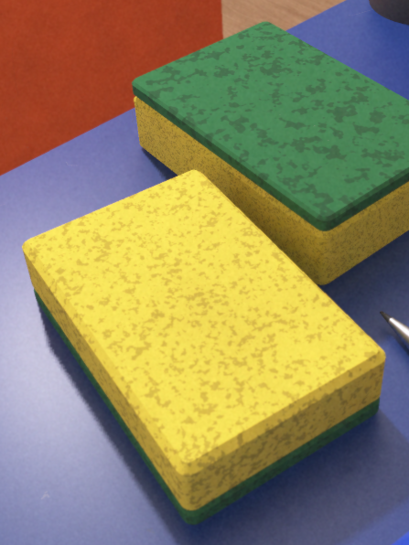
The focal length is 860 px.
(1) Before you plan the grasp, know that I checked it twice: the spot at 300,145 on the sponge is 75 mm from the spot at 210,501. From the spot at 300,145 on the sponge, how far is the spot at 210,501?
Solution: 75 mm.
